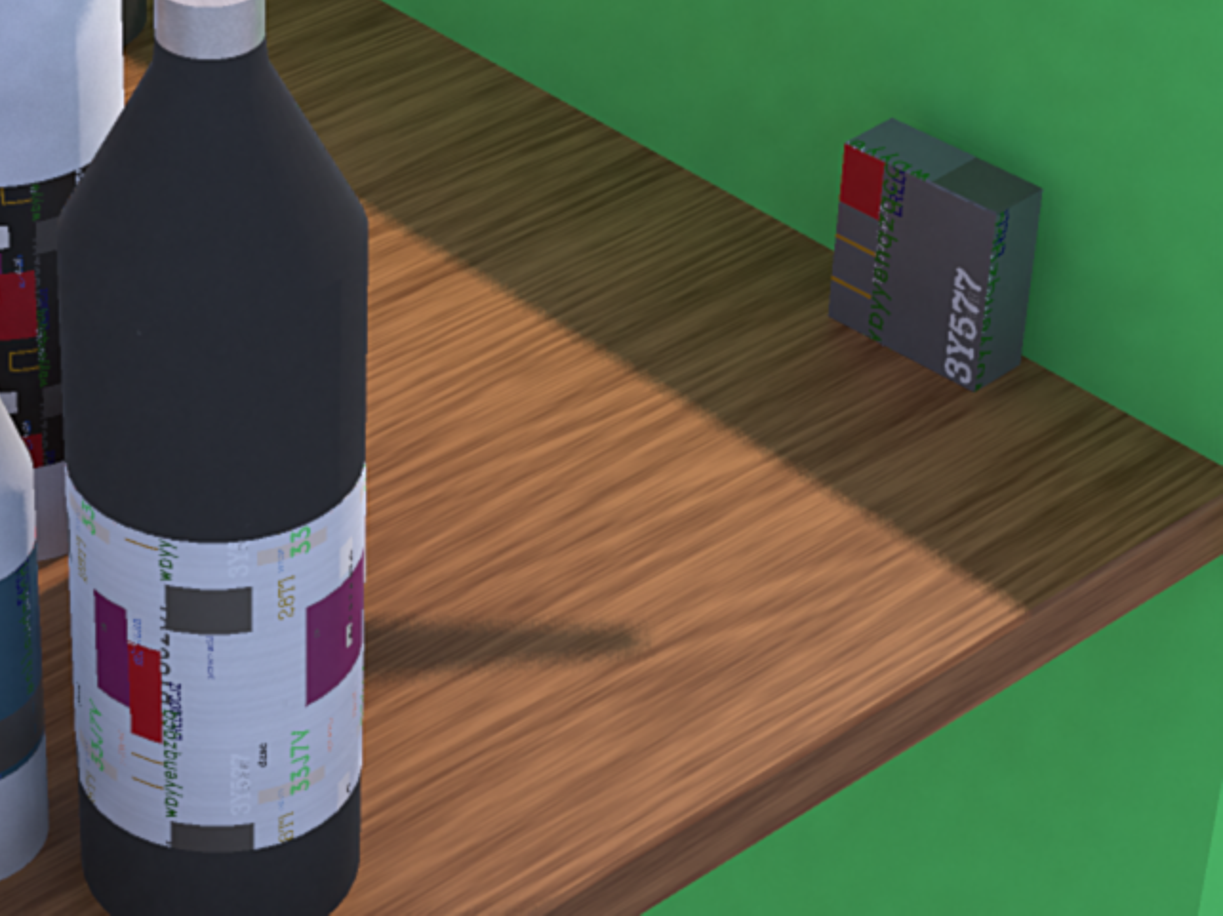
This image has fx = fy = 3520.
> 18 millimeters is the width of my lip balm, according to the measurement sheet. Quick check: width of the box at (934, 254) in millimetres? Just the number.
77
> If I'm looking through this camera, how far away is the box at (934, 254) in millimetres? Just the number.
1315
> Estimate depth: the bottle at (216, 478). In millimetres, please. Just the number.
982
